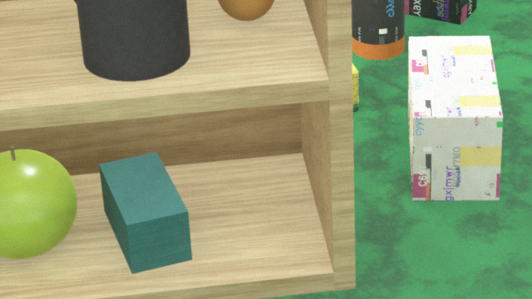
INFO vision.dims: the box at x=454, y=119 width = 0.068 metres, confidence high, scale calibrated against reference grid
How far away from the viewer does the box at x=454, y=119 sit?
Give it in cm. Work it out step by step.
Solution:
Real size = 6.8 cm (as stated)
Opposite edges: (408, 118), (502, 118)
Size in pixels = 502 - 408 = 94 px
Focal length ~ 1410 px
Distance = focal length * real size / size in pixels = 1410 * 6.8 / 94 = 102.0 cm
